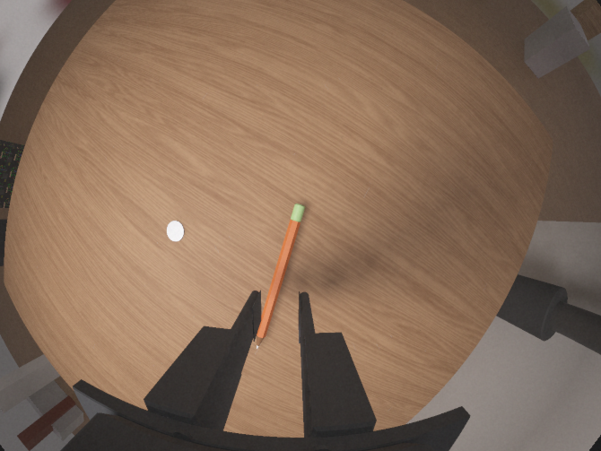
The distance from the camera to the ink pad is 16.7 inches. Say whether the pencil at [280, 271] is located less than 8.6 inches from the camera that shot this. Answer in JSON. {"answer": true}
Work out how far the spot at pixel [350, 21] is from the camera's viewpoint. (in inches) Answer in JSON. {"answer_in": 7.3}
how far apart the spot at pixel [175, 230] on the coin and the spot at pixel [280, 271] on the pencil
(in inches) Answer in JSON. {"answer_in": 4.1}
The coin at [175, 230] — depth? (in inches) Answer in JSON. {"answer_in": 7.6}
